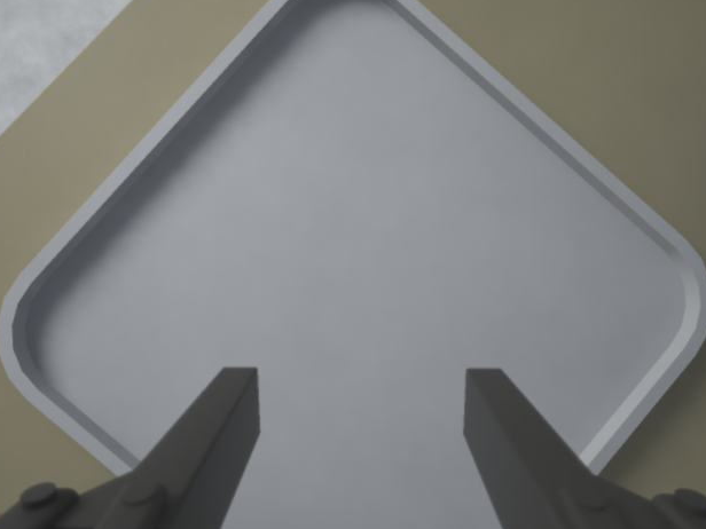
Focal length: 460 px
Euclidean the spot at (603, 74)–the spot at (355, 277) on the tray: 6.9 inches
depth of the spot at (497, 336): 9.4 inches
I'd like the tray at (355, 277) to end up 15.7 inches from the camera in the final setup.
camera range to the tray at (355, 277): 9.3 inches
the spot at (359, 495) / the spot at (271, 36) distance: 9.5 inches
